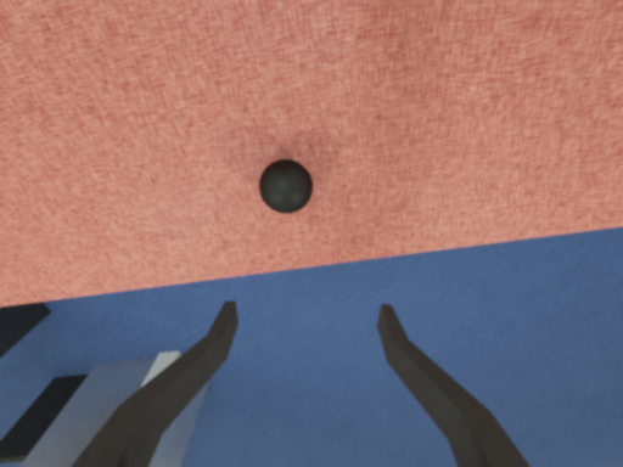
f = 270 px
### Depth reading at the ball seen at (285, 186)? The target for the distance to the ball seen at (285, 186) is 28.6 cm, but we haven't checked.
29.9 cm

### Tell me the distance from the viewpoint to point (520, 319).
137.2 cm

